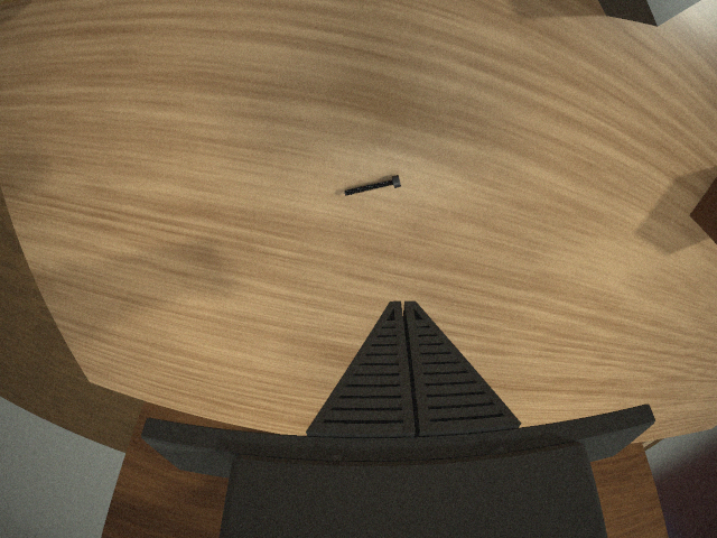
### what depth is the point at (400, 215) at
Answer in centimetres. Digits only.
17.6

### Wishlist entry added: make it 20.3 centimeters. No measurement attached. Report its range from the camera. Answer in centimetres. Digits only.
17.6

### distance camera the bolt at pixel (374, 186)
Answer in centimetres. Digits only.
16.2

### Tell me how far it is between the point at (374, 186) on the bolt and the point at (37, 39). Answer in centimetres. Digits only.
19.6

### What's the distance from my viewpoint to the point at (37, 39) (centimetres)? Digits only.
10.6

